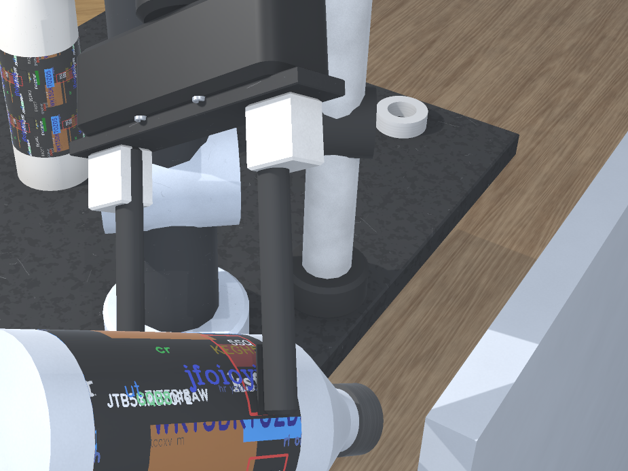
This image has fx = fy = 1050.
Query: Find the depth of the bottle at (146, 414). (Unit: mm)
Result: 325
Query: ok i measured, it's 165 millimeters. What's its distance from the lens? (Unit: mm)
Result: 165
